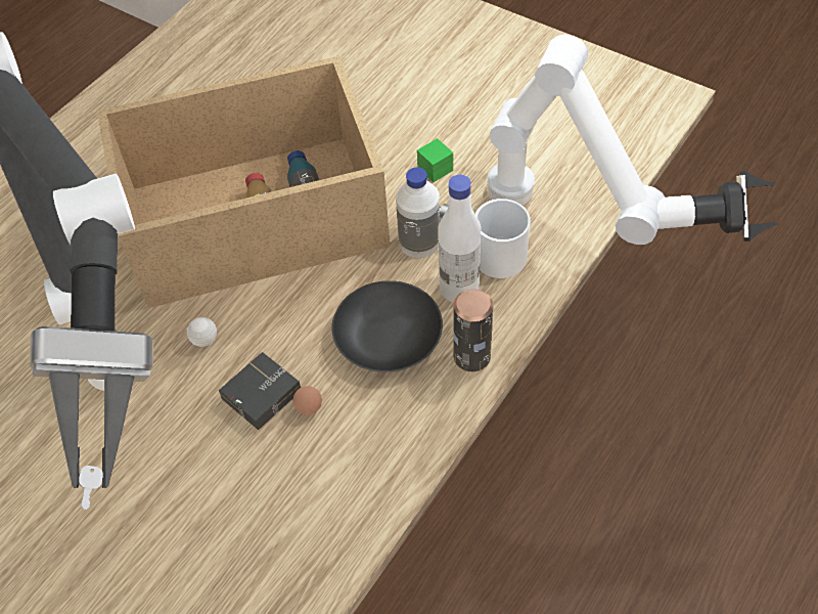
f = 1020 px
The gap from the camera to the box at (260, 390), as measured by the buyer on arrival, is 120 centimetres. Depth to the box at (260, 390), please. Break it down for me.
Distance = 120.0 cm (your figure)
No estimate is needed, so the answer is 120.0 cm.
